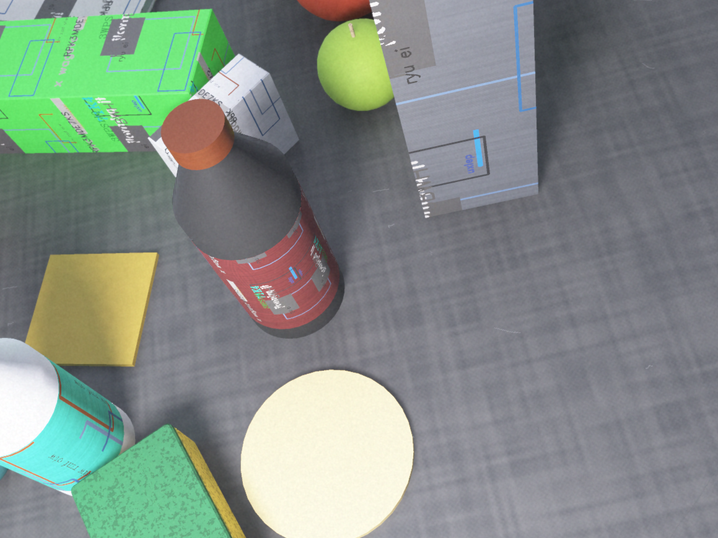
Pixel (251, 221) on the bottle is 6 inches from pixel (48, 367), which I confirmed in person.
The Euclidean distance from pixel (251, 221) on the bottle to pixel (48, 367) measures 6 inches.
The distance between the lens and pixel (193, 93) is 25 inches.
